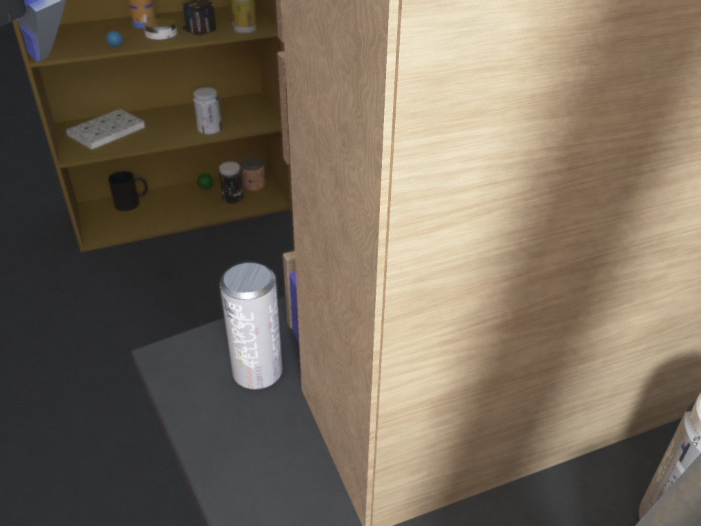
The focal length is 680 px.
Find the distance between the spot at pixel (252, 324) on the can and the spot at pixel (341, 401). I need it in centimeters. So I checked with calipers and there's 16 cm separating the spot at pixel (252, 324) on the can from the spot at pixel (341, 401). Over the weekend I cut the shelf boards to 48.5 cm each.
16 cm.
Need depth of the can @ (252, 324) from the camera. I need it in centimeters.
76.5 cm.
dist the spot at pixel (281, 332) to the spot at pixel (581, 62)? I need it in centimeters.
58.5 cm.
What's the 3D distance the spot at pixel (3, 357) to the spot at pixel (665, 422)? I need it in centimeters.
187.5 cm.
